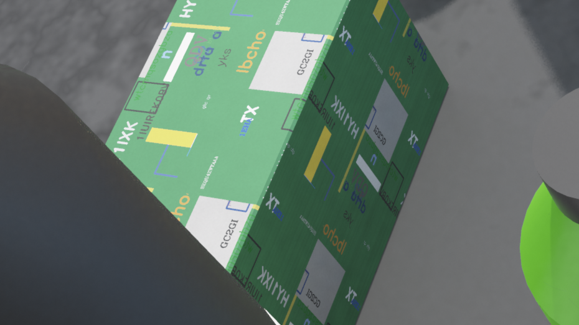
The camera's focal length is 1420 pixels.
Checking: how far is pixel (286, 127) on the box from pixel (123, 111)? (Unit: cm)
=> Looks like 6.1 cm.
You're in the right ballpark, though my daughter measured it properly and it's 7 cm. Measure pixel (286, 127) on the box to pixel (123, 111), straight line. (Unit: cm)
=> That's given as 7 cm.
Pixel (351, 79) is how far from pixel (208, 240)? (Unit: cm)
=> Straight line: 8.3 cm.
